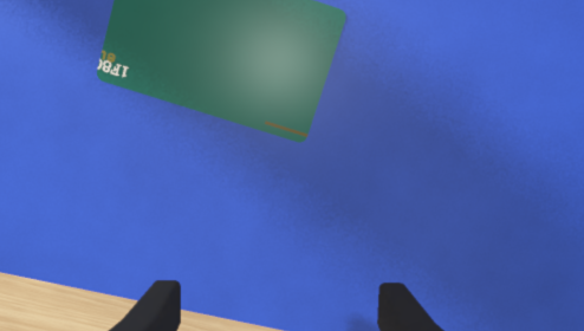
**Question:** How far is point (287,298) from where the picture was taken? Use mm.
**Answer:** 198 mm.

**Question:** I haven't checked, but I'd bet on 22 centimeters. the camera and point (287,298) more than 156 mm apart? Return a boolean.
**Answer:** True

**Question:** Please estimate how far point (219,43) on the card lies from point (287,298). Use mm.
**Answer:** 110 mm.

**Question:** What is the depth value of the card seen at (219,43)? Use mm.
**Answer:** 173 mm.

